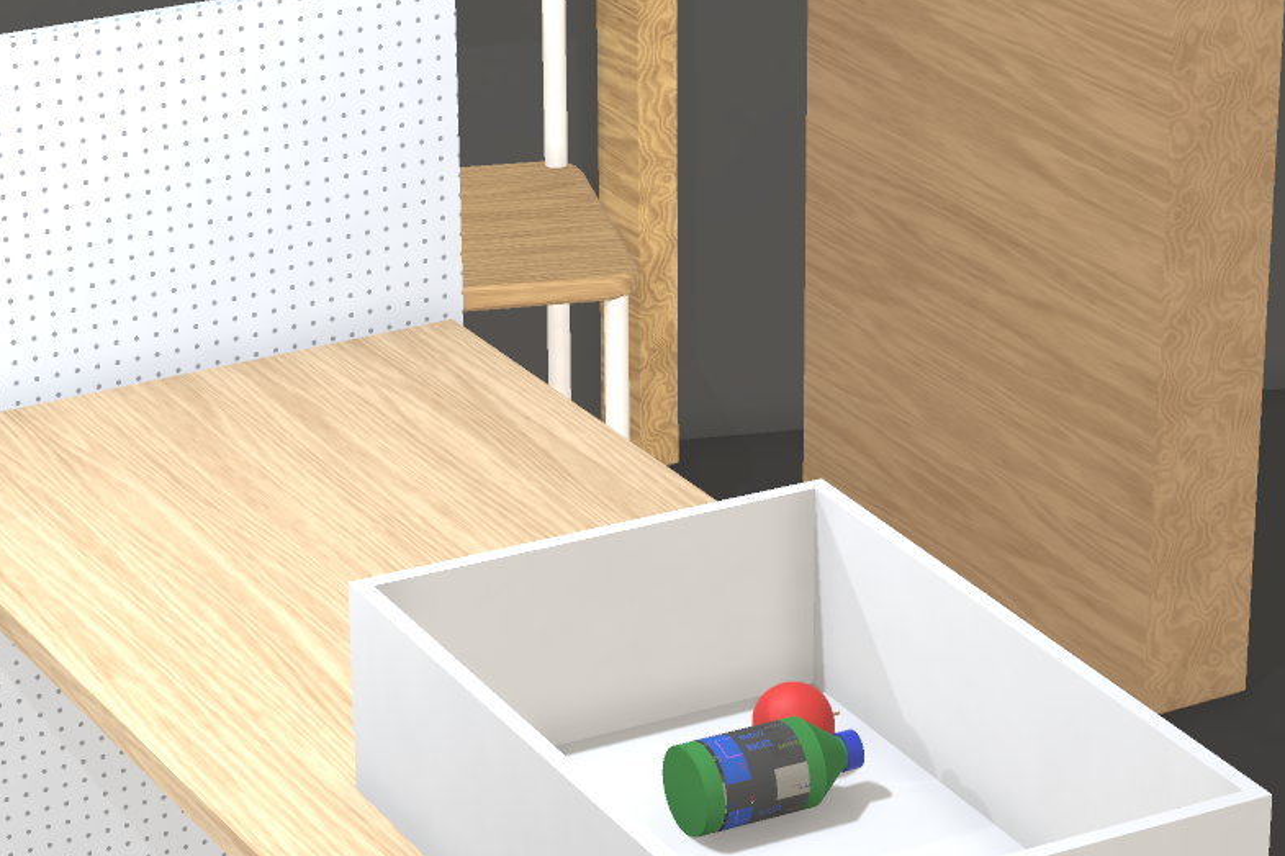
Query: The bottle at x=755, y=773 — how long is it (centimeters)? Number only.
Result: 15
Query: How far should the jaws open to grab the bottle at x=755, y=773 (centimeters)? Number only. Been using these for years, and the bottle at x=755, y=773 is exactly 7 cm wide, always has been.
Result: 7
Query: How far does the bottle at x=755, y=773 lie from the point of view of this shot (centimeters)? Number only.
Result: 323
